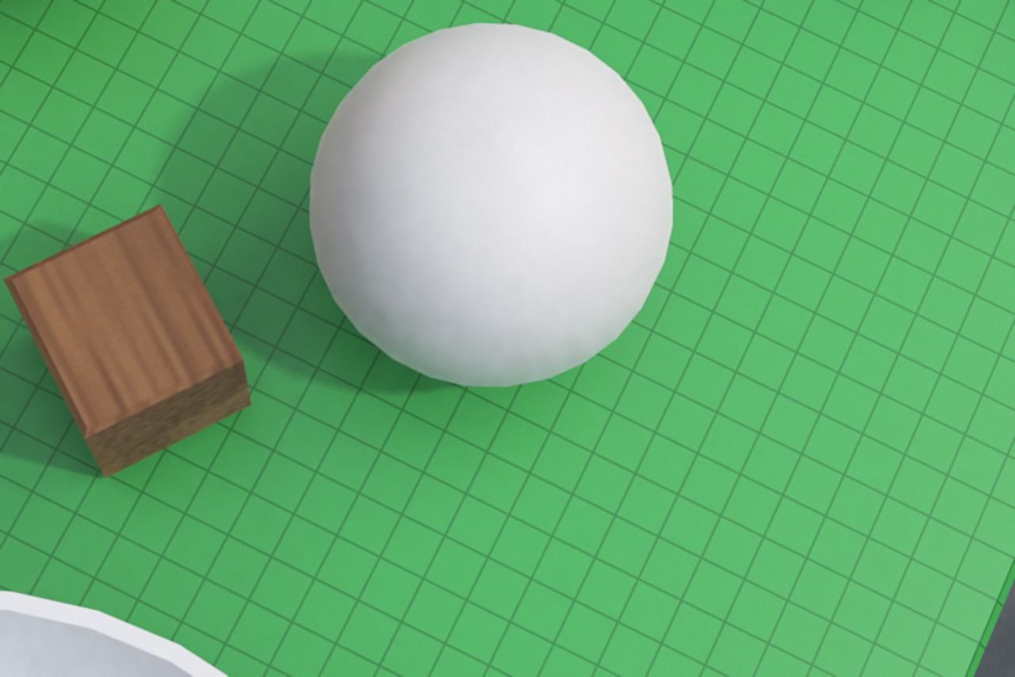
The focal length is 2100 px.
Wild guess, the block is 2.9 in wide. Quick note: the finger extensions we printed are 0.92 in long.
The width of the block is 1.2 in.
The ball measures 2.5 in across.
